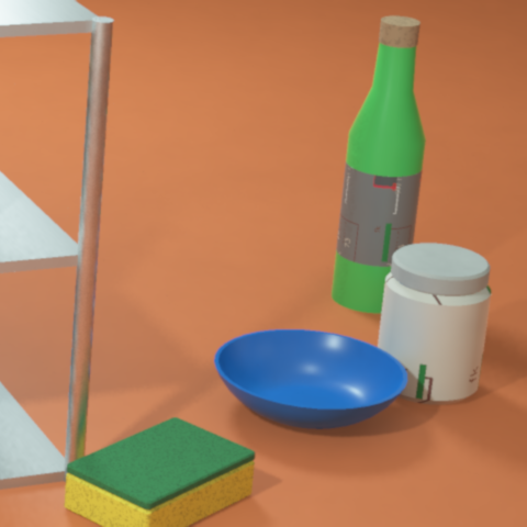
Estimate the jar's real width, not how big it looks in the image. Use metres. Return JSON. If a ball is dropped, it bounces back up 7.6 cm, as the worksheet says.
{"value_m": 0.07}
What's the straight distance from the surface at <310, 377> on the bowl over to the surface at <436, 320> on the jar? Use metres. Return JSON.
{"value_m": 0.11}
